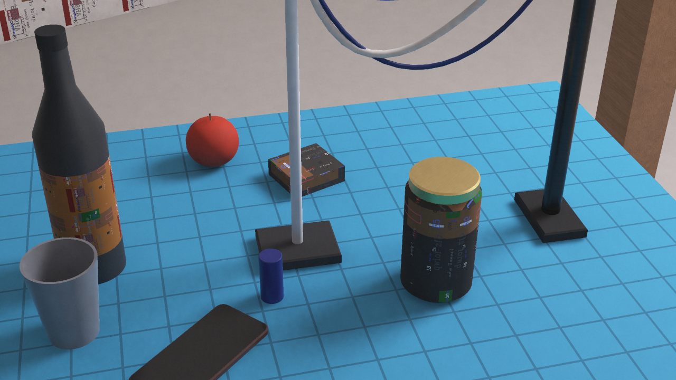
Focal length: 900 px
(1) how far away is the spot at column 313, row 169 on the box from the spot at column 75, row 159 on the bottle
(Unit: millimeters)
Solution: ~352 mm
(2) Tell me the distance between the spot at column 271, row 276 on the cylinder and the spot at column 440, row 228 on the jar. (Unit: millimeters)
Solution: approx 194 mm
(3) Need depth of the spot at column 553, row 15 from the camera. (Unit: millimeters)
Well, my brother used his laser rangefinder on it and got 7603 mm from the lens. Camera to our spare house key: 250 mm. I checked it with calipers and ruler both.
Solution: It's 7603 mm away.
